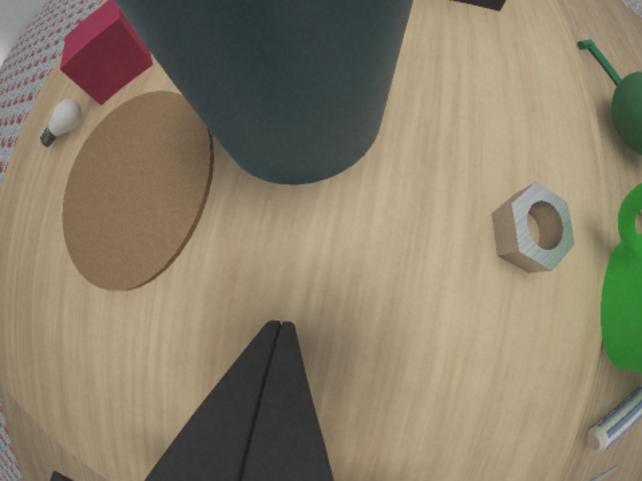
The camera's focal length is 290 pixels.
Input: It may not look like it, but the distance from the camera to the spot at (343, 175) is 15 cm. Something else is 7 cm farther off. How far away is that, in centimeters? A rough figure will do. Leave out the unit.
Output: 22
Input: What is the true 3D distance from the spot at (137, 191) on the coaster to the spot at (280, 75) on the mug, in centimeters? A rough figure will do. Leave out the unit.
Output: 13
